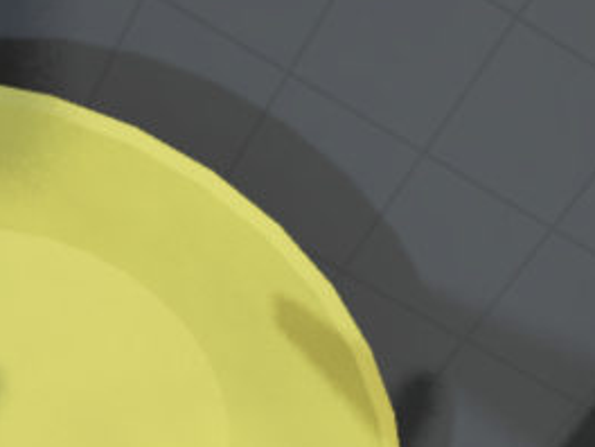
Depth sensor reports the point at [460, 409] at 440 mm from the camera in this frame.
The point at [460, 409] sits 440 mm from the camera.
